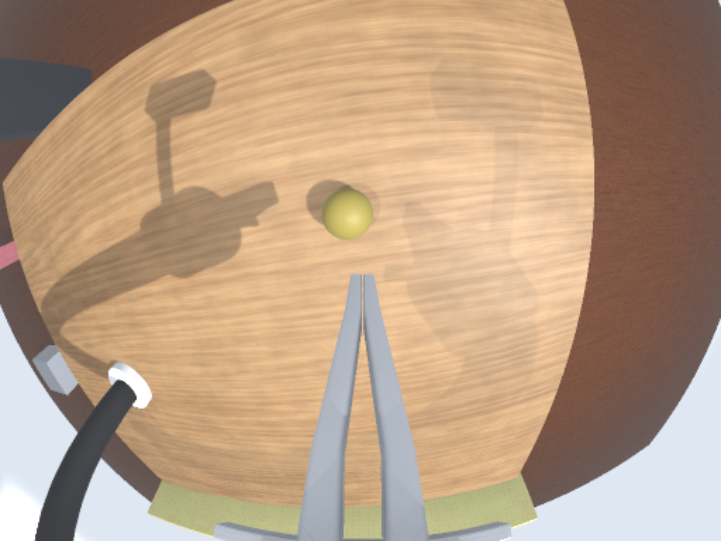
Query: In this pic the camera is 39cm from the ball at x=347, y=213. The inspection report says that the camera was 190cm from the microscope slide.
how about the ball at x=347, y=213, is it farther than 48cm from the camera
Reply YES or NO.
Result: NO.
